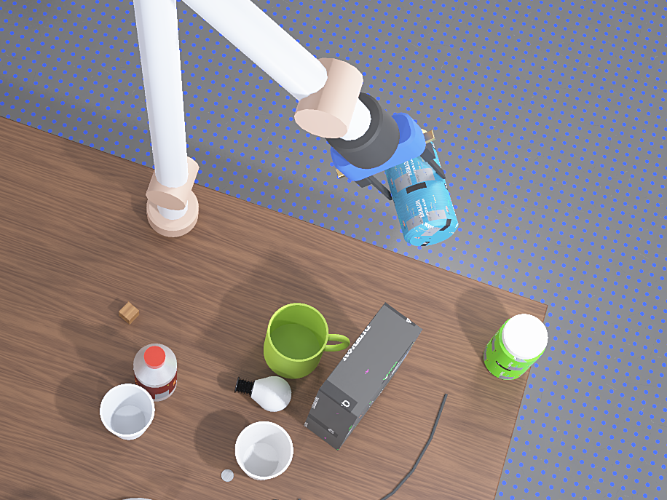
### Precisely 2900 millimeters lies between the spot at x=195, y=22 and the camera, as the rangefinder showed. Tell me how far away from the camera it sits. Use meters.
2.9 meters

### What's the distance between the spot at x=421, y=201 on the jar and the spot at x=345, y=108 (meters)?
0.29 meters

